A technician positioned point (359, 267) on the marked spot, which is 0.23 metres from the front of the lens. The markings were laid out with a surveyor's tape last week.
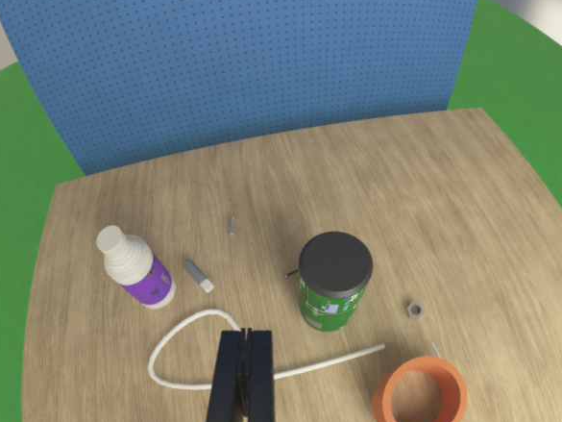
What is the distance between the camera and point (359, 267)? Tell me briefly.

0.23 metres from the camera.

